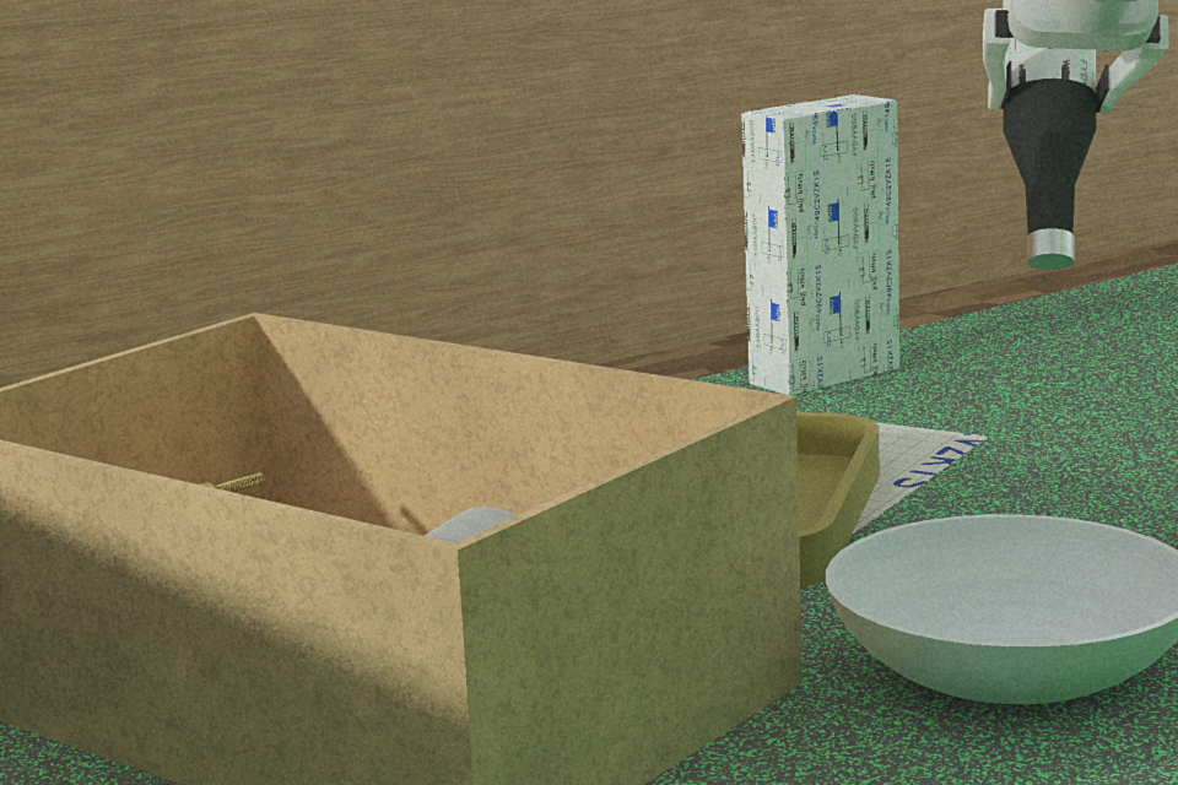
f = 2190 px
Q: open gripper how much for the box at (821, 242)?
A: Somewhere near 9.4cm.
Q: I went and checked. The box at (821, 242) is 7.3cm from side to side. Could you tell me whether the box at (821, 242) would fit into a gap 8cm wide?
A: yes
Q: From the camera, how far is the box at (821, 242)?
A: The depth is 99cm.
